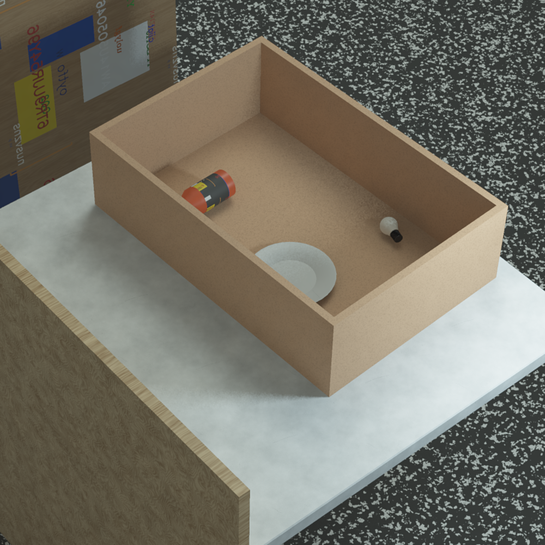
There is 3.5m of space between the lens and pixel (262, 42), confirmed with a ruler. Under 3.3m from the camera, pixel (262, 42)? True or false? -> false
